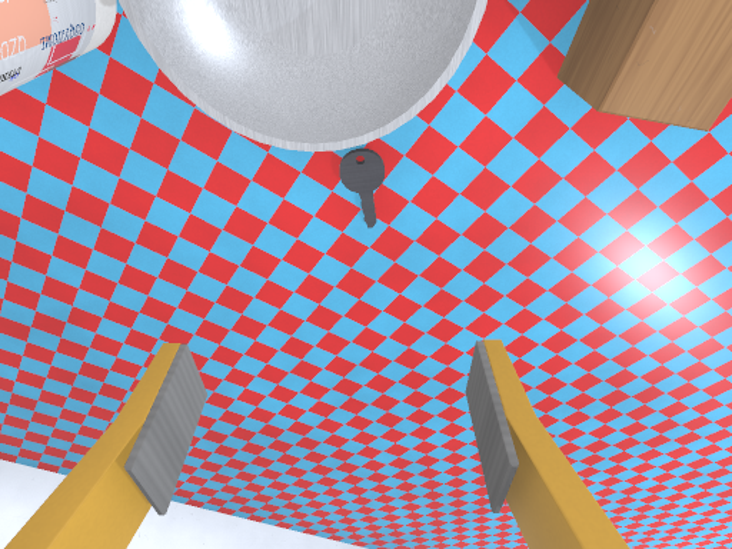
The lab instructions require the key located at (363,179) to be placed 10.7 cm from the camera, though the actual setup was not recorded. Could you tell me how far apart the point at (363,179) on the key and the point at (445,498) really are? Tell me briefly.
34.2 cm
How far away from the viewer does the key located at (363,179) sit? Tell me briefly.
The depth is 18.4 cm.
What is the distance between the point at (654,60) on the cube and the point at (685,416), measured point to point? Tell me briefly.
Somewhere around 29.5 cm.
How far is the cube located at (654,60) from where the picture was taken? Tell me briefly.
Estimated at 12.2 cm.
